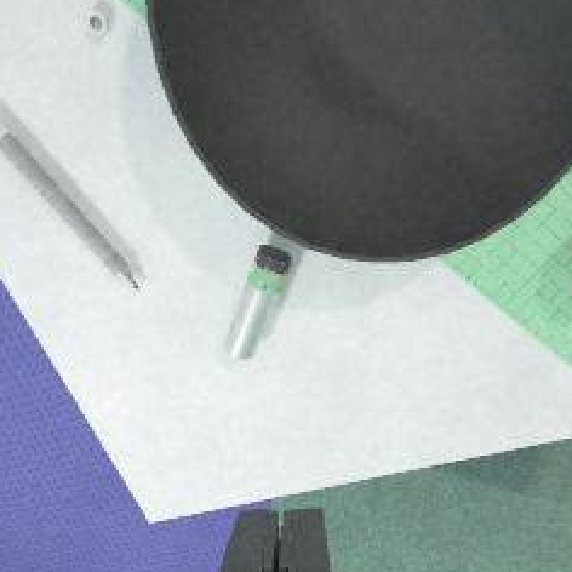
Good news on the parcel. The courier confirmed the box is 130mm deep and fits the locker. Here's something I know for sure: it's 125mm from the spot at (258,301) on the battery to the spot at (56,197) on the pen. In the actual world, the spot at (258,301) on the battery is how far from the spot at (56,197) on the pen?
A straight line from the spot at (258,301) on the battery to the spot at (56,197) on the pen would be 125mm long.
